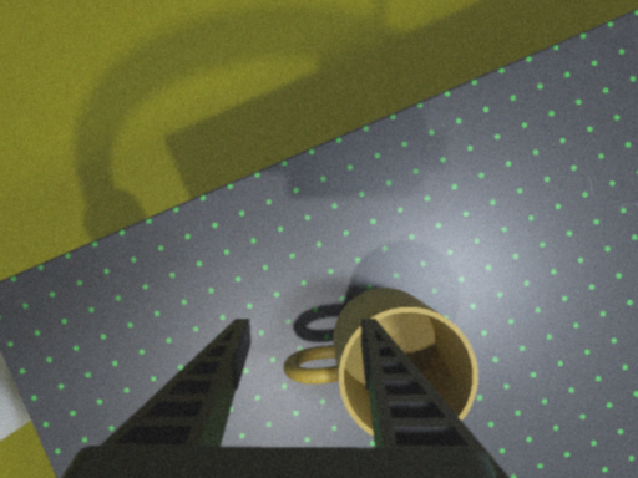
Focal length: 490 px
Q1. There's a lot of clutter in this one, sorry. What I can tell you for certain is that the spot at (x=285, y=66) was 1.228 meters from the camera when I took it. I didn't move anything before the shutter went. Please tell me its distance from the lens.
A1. 1.228 meters

